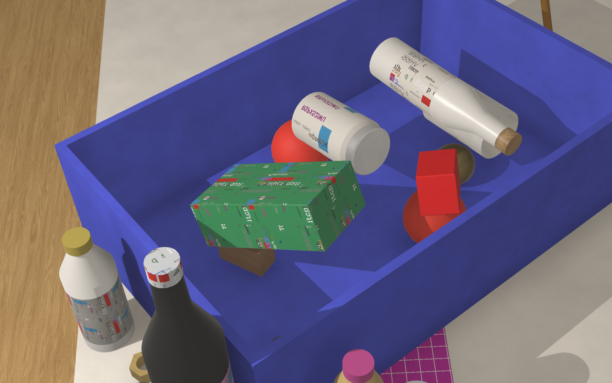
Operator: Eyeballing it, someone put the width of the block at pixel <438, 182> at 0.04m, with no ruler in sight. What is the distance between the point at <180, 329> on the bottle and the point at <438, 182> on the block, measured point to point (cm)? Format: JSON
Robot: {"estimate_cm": 37.1}
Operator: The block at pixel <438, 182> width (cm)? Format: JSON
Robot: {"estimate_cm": 4.8}
